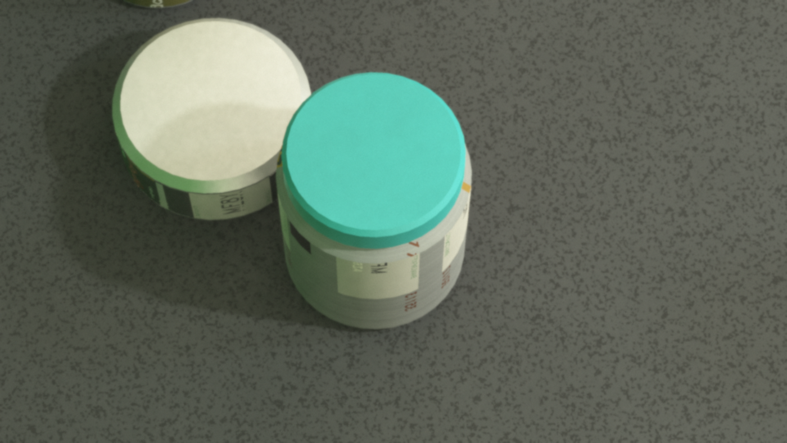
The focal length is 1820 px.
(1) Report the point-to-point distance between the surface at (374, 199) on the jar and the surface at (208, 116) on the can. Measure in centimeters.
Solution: Close to 11.5 cm.
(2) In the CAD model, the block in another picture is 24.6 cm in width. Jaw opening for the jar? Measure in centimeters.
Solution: Just about 7.4 cm.
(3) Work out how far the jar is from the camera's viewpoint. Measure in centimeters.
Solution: 68.8 cm from the camera.
